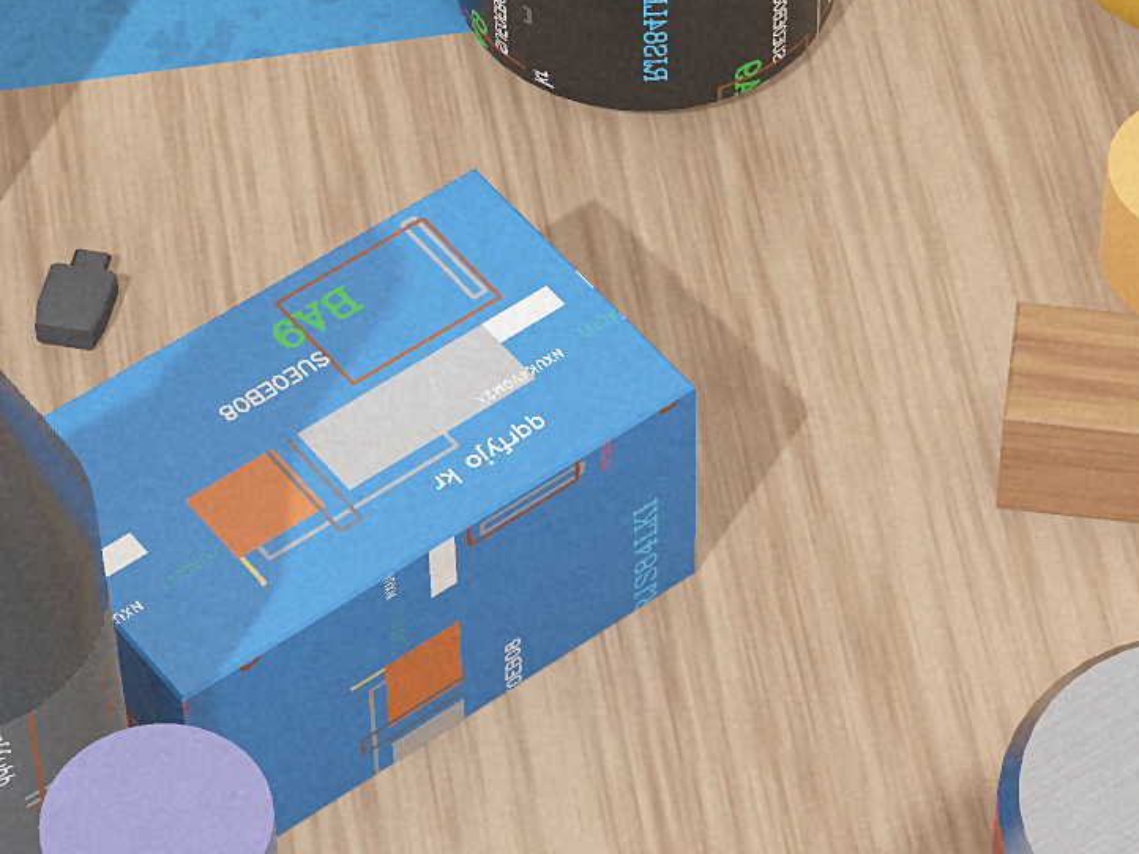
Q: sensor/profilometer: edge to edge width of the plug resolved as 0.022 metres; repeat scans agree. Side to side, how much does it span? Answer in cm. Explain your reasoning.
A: Physical size = 2.2 cm (as stated)
No estimate is needed, so the answer is 2.2 cm.
